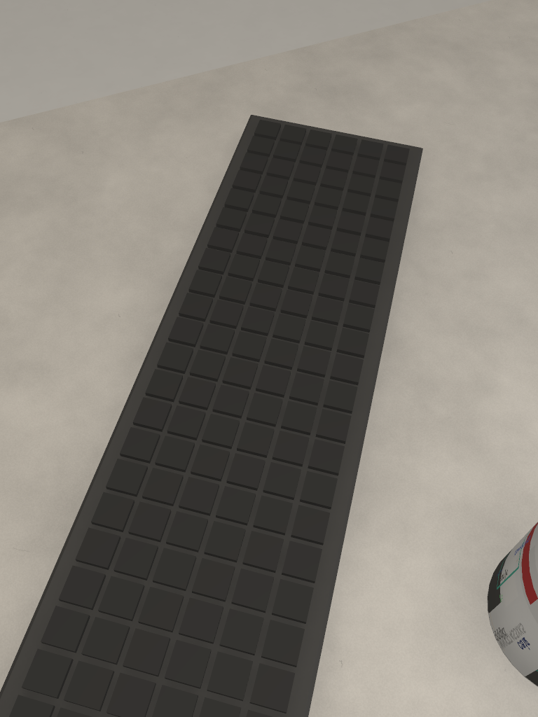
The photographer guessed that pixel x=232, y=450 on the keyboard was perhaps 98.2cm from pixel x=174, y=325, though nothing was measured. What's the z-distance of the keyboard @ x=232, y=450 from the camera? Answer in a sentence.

The scene depth at the keyboard @ x=232, y=450 is 37cm.

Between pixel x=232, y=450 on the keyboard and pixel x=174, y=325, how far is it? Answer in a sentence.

Taking depth into account, pixel x=232, y=450 on the keyboard and pixel x=174, y=325 are 8.6cm apart.

